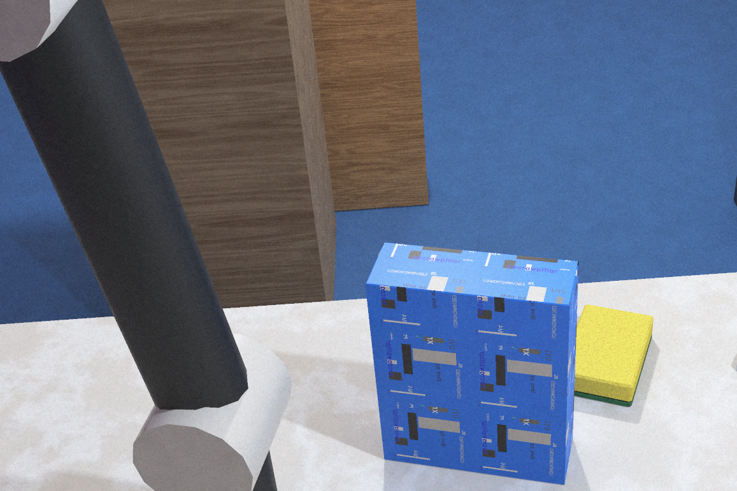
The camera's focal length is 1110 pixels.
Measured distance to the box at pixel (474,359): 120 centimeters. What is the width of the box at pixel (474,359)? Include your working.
Depth = 120.0 cm (from the question)
Edge pixels: (372, 353), (574, 373)
Size in pixels = √((574 − 372)² + (373 − 353)²) = 203 px
Actual size = depth × size in pixels / focal length = 120.0 × 203 / 1110 = 21.9 cm
